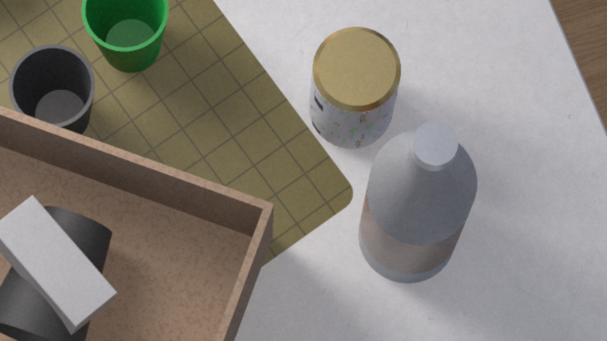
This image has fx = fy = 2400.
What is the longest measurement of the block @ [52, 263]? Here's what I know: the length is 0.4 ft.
0.4 ft
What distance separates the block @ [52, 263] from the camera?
~7.1 ft
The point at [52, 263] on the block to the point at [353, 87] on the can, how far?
~1 ft
